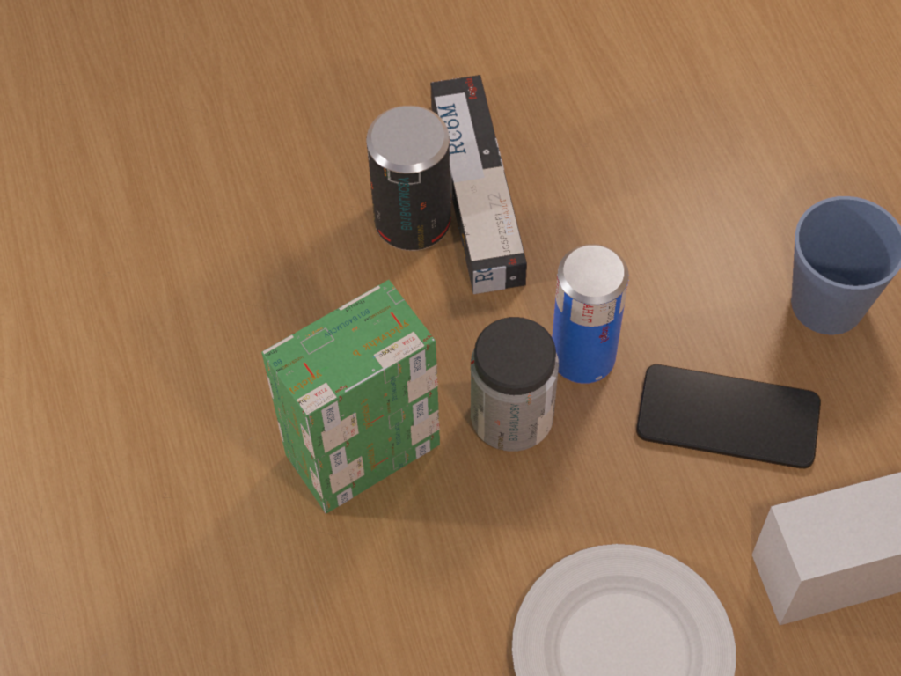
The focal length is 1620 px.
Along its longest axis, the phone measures 141 mm.
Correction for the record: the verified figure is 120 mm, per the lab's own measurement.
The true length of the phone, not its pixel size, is 120 mm.
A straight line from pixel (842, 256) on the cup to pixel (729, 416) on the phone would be 147 mm long.
